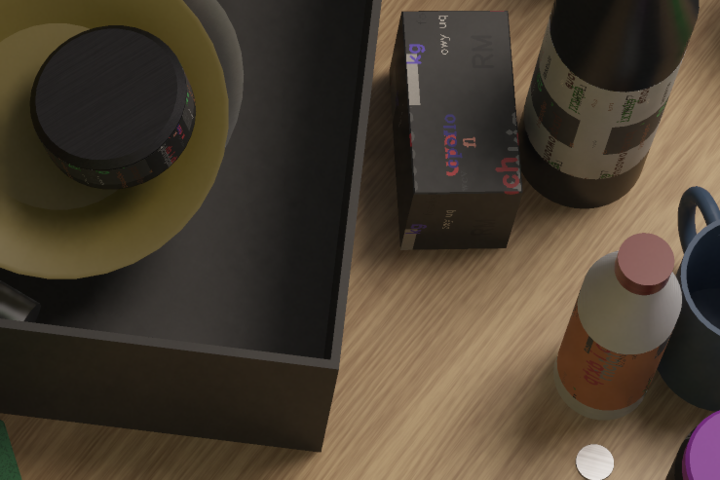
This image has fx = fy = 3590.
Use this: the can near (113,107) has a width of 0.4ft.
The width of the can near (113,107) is 0.4ft.
